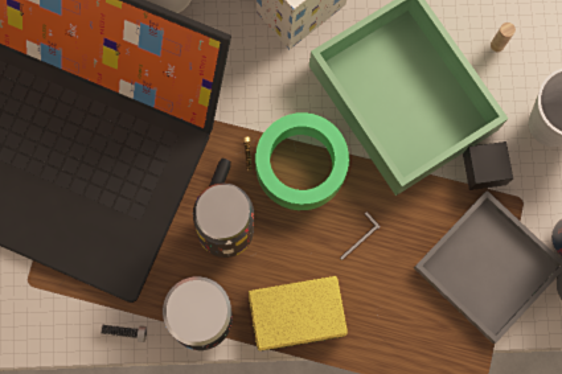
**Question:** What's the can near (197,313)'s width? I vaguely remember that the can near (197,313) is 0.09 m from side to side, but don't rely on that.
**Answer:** Edge to edge, the can near (197,313) spans 0.07 m.

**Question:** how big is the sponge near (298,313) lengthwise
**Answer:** The longest visible dimension of the sponge near (298,313) is 0.1 m.

